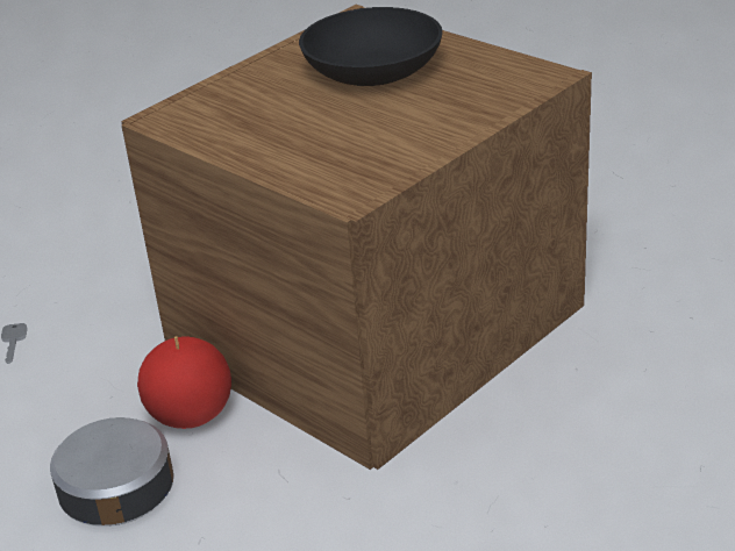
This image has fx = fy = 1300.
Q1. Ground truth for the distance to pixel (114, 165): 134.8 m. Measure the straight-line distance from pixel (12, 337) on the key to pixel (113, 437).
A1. Around 21.4 cm, point to point.

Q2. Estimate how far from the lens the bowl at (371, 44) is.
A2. The depth is 102.3 cm.

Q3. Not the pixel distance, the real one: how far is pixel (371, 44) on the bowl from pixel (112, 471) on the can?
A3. roughly 38.5 cm

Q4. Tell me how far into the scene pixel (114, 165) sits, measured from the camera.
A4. About 134.8 cm, going by the photo. Is 134.8 m a typo?

